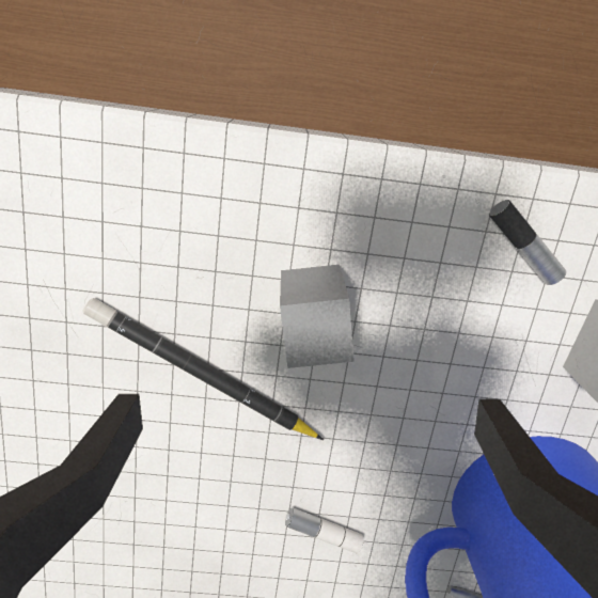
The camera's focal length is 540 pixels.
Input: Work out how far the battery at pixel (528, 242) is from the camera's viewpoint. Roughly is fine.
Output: 0.23 meters.
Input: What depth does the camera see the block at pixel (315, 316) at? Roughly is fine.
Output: 0.21 meters.
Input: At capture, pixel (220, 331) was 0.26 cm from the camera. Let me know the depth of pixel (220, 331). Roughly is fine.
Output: That 0.26 cm doesn't fit this picture. I'd estimate 0.26 meters.
